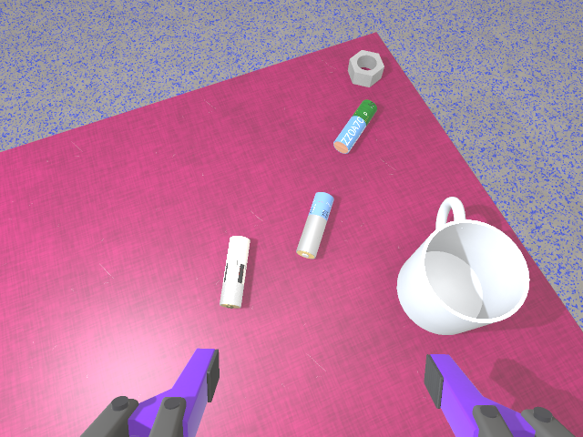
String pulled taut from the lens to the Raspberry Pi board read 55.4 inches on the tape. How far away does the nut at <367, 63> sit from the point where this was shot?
approx. 19.8 inches

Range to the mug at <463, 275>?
approx. 15.6 inches

